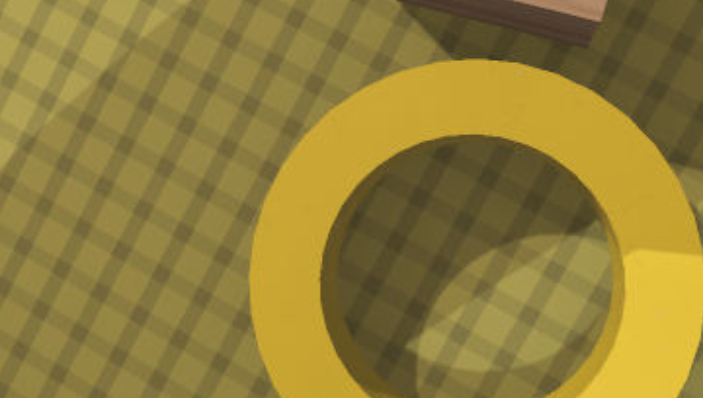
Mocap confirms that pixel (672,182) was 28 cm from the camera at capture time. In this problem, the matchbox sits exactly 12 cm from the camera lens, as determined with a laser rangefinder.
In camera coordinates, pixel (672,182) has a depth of 28 cm.
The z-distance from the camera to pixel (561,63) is 31.9 cm.
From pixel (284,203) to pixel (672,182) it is 13.1 cm.
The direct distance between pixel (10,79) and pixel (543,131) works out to 21.7 cm.
